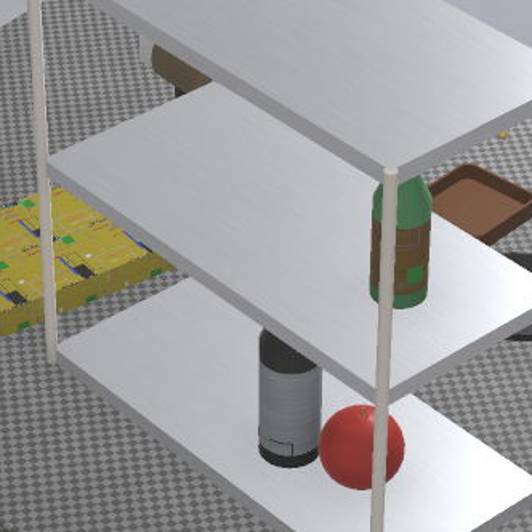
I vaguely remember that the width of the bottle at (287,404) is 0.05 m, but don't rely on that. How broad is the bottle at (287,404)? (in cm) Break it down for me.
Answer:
Depth ≈ 235.3 cm
Edges: (258, 397), (321, 397)
Size in the image = 321 - 258 = 63 px
Focal length ≈ 2590 px
True size = depth · size in the image / focal length = 235.3 · 63 / 2590 = 5.7 cm
